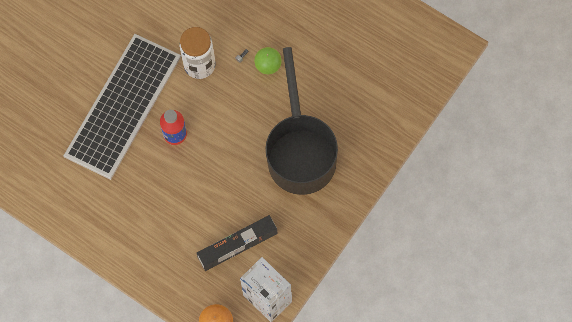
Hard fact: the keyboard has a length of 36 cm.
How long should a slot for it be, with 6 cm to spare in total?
42 cm
